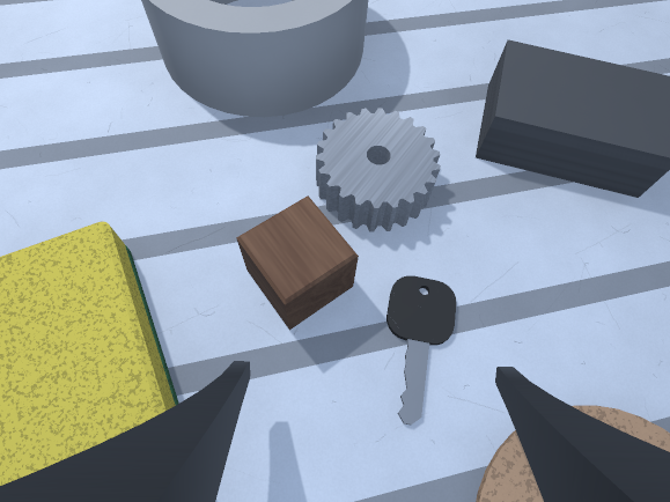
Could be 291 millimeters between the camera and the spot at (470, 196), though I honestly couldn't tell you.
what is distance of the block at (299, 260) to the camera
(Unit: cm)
The block at (299, 260) sits about 16 centimeters away.
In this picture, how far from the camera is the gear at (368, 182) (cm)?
It's about 18.9 centimeters away.
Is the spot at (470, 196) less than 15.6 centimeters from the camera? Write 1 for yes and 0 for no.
0
